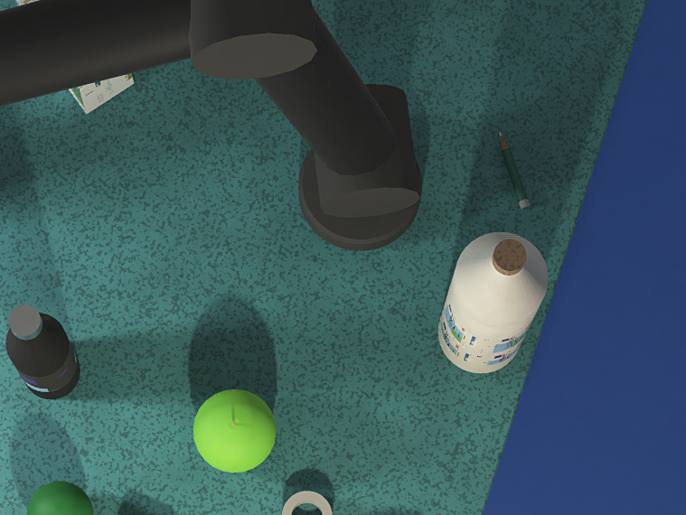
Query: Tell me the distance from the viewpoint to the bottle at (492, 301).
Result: Depth: 1.93 meters.
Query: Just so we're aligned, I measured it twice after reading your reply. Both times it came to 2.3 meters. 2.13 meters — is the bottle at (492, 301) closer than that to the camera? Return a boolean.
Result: False
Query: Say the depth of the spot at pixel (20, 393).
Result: The camera is 2.57 meters from the spot at pixel (20, 393).
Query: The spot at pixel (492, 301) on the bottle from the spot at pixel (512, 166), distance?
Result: 0.39 meters
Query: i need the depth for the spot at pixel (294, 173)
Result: 2.65 meters.
